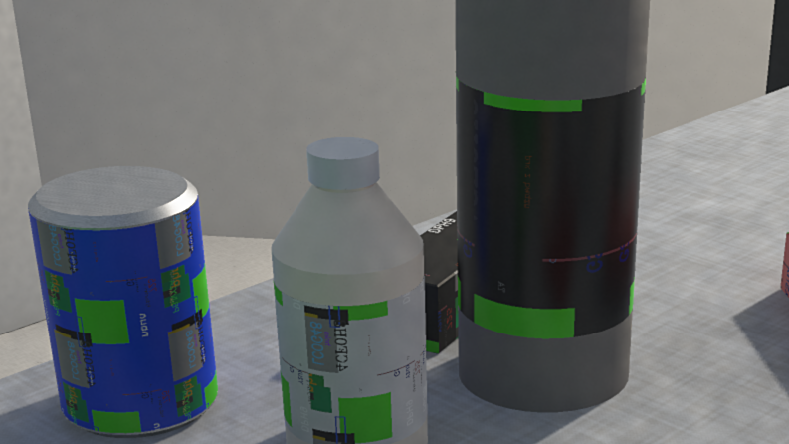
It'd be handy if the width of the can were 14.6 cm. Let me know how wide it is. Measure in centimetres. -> 7.2 cm
